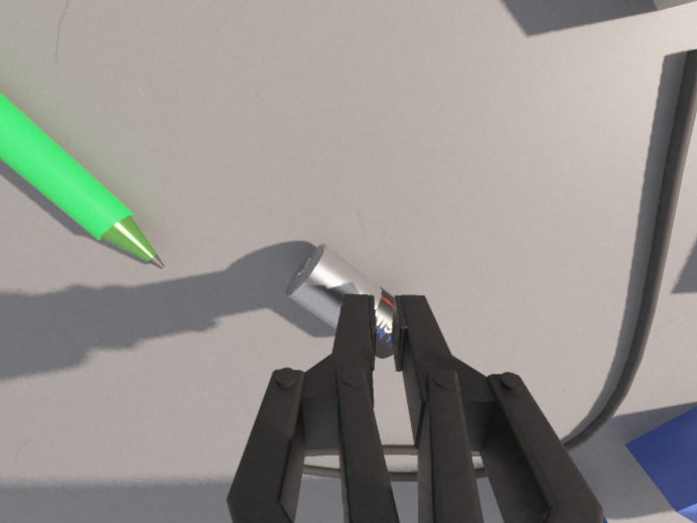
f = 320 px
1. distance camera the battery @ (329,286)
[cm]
11.9 centimeters
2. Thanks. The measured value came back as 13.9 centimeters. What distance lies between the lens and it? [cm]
13.9 centimeters
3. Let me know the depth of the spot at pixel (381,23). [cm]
11.7 centimeters
